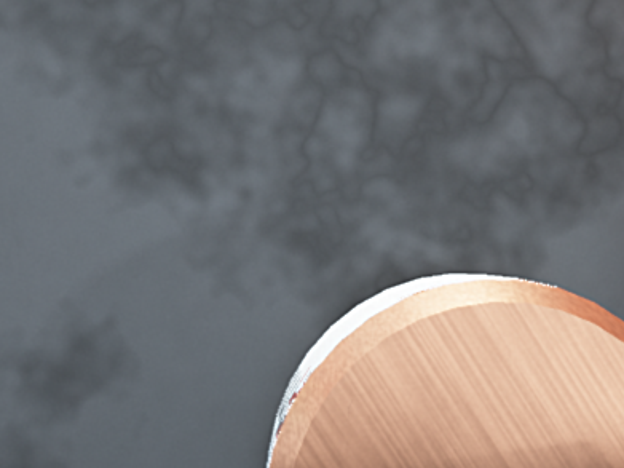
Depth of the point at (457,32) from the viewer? 6.3 inches
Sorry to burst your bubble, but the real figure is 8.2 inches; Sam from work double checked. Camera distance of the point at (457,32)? 8.2 inches
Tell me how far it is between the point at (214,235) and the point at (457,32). 3.7 inches
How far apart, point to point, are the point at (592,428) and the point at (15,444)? 6.1 inches
